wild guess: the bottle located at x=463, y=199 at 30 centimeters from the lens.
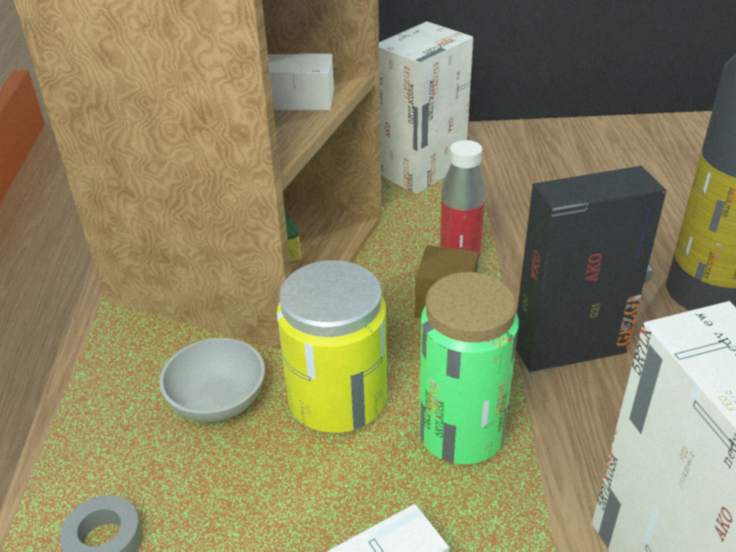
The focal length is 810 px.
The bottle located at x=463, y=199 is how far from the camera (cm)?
78.6 cm, roughly.
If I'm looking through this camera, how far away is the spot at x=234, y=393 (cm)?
Somewhere near 71.8 cm.
